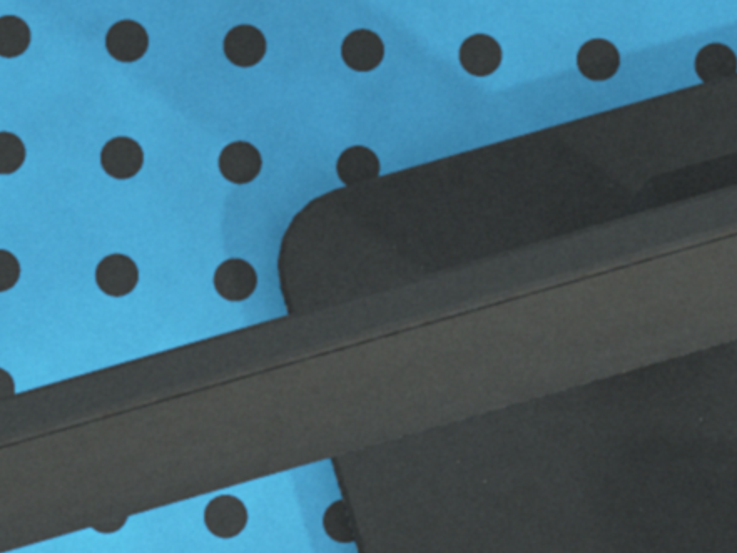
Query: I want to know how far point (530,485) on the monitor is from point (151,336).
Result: 0.132 meters
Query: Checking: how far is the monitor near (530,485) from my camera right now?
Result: 1.088 meters
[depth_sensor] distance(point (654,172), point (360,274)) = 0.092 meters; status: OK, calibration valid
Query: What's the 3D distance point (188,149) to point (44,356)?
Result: 0.075 meters
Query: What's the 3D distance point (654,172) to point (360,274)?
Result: 0.092 meters
